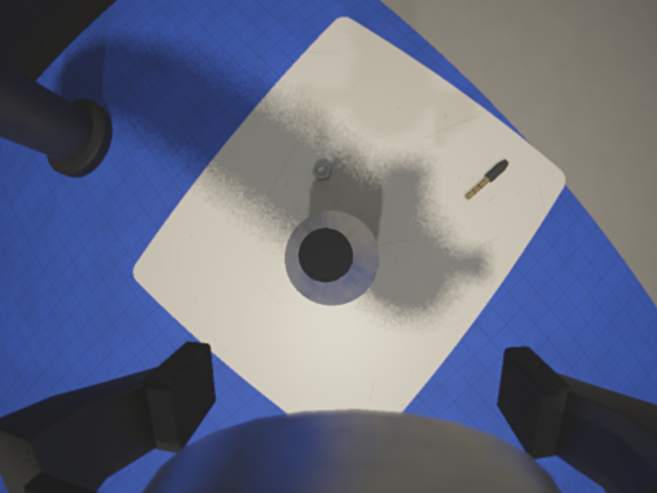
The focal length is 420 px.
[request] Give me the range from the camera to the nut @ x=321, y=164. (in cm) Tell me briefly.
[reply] It's 38.2 centimetres away.
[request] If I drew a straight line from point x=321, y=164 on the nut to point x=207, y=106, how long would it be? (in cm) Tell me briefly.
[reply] Somewhere around 13.9 centimetres.
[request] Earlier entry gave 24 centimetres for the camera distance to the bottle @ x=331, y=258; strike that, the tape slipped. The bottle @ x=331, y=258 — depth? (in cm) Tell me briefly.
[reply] 22.7 centimetres from the camera.
